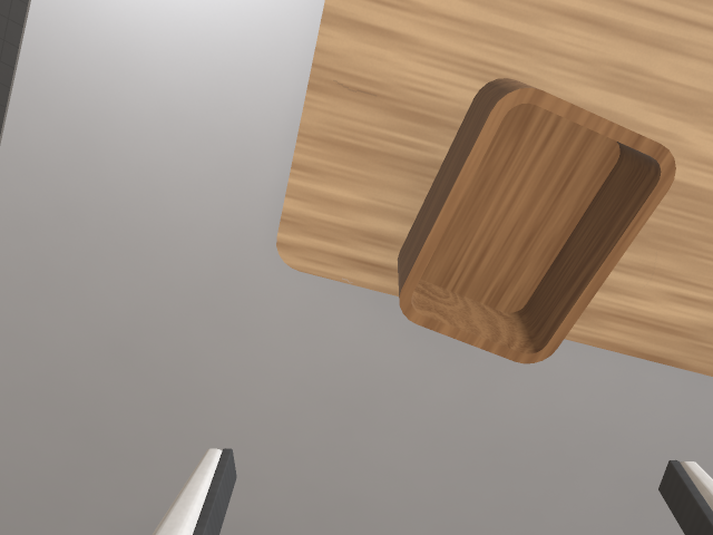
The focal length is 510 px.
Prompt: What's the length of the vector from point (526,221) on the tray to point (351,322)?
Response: It's about 9 centimeters.

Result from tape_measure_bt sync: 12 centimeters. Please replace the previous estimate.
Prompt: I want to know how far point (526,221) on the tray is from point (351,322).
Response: According to the information above, 12 centimeters.

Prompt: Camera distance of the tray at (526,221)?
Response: The depth is 27 centimeters.

